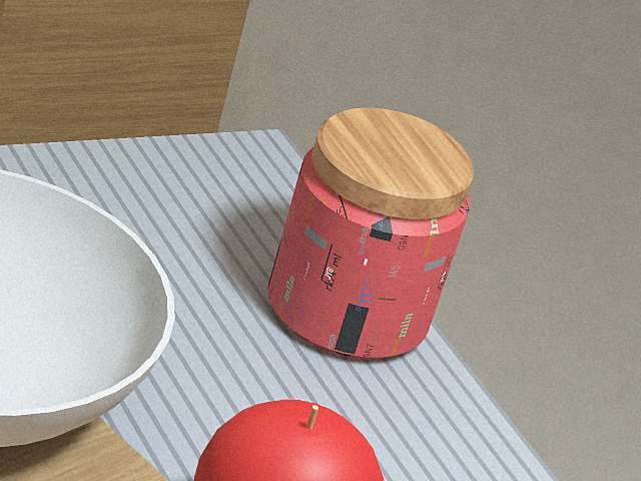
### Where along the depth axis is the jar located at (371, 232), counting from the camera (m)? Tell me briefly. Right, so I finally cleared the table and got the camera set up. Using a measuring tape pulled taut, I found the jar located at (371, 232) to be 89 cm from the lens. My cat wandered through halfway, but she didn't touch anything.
0.89 m.

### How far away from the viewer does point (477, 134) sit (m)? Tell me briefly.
The depth is 2.662 m.

